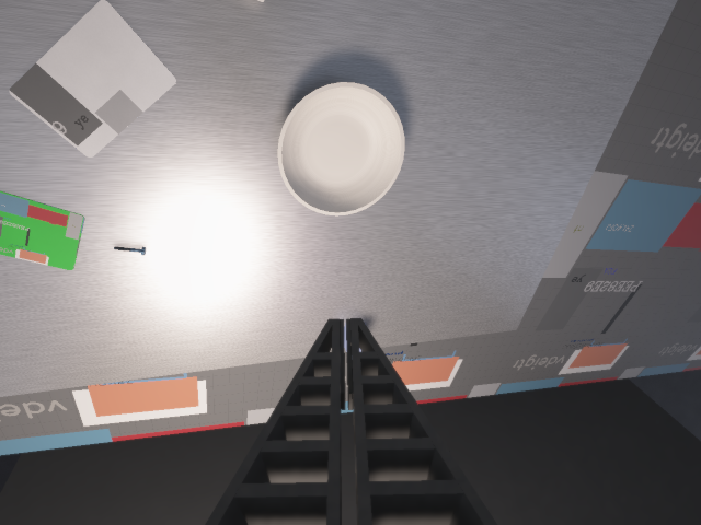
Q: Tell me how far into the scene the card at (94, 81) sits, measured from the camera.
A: ~21.5 cm
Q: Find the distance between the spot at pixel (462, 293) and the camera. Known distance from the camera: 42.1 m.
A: That 42.1 m doesn't fit this picture. I'd estimate 42.1 cm.
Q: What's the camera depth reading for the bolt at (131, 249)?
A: ~27.5 cm
